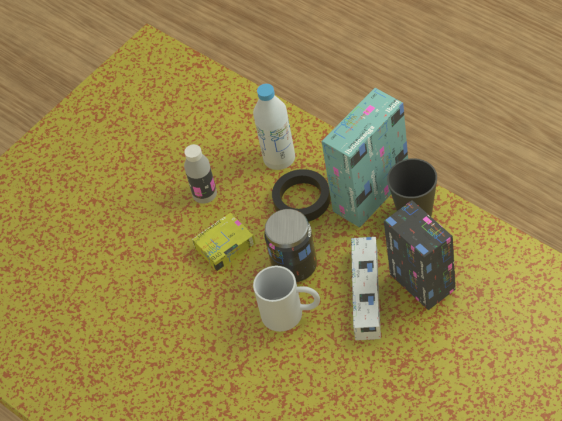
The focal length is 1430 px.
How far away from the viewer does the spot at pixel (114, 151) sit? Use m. Around 2.77 m
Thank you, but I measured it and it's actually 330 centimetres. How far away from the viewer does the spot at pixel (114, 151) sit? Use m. 3.3 m
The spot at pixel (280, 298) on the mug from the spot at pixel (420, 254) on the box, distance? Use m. Around 0.36 m
